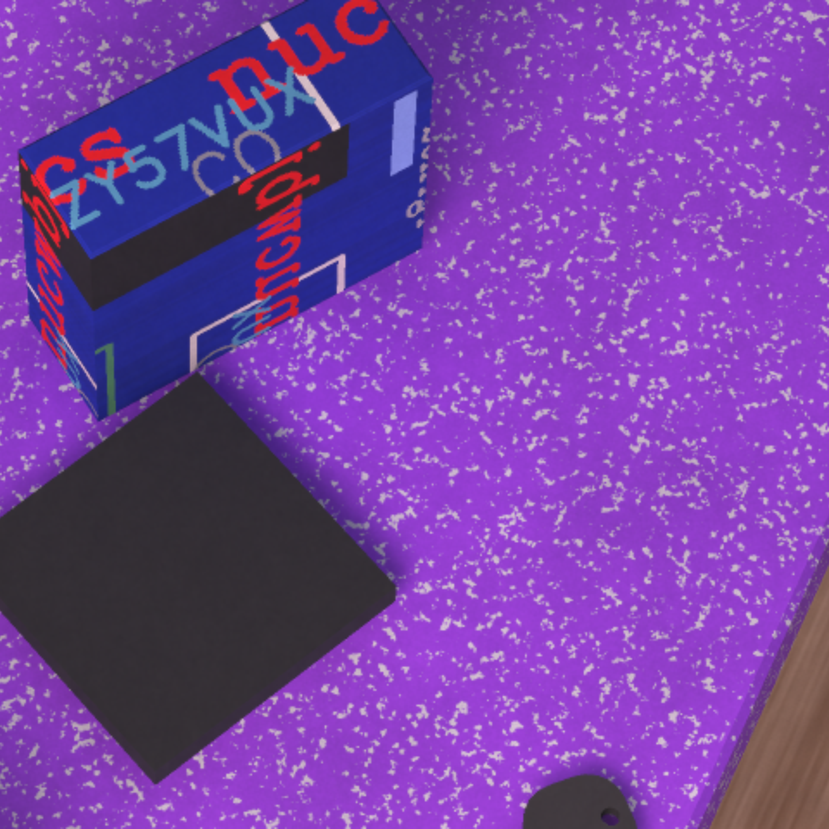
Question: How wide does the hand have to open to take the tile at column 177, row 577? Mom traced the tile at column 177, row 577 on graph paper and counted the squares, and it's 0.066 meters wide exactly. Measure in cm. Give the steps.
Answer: Physical span ≈ 6.6 cm (from the question)
Answer: 6.6 cm
